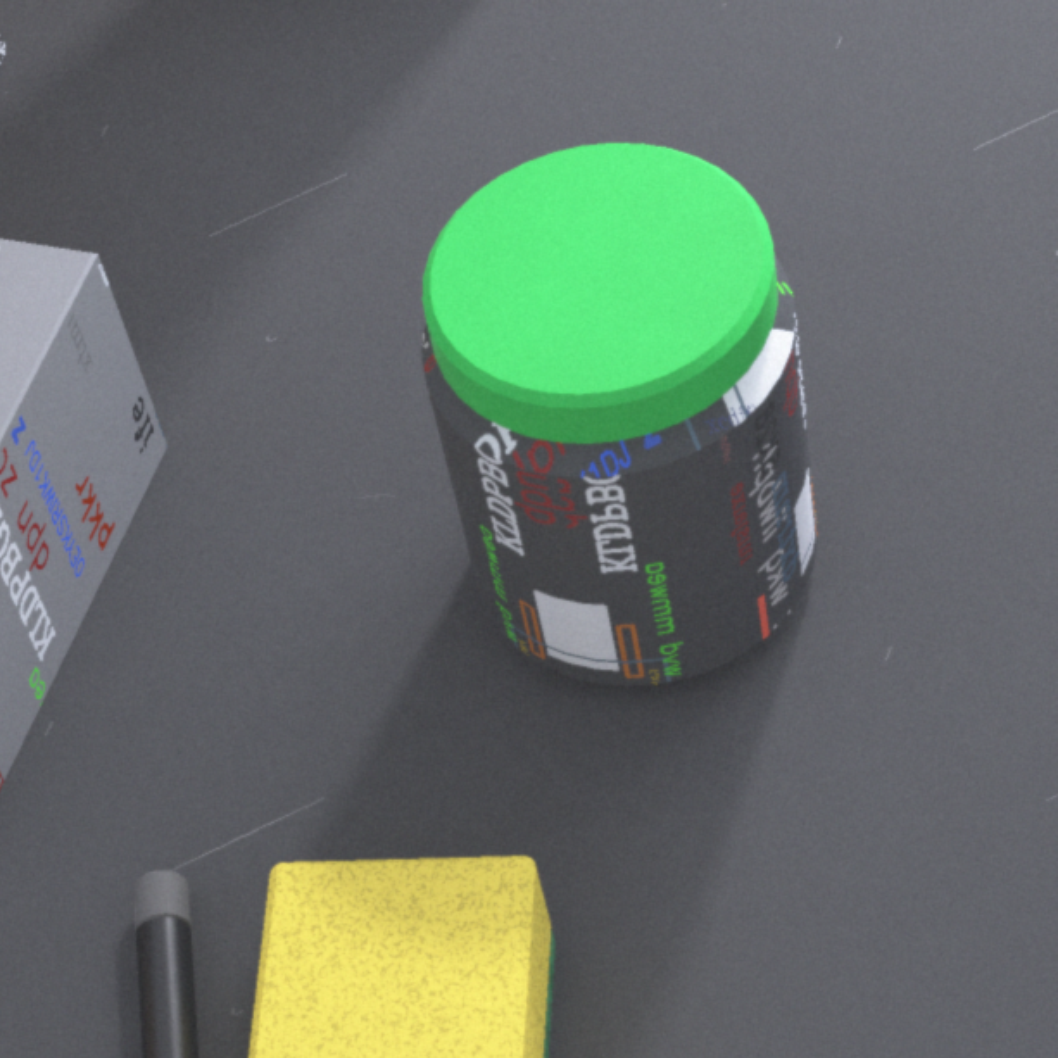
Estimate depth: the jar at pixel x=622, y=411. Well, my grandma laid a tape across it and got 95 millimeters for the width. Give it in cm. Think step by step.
True span ~ 9.5 cm (given)
Edge pixels: (445, 459), (800, 370)
Span in pixels = sqrt((800 - 445)**2 + (459 - 370)**2) = 366 px
Focal length ~ 3160 px
Distance from the camera = focal length * true span / span in pixels = 3160 * 9.5 / 366 = 82.0 cm
